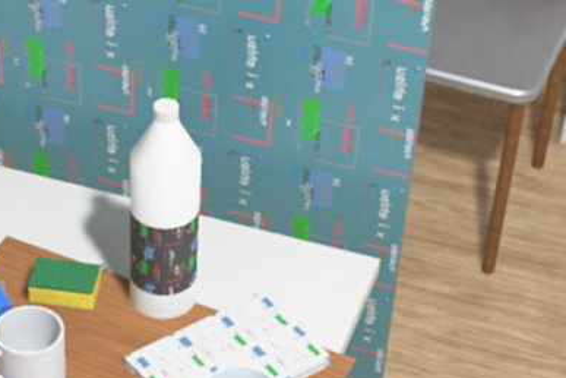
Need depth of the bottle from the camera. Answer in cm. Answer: 223 cm
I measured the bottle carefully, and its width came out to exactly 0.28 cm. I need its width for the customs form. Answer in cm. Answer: Roughly 8 cm. The 0.28 cm figure must have the wrong number or unit.
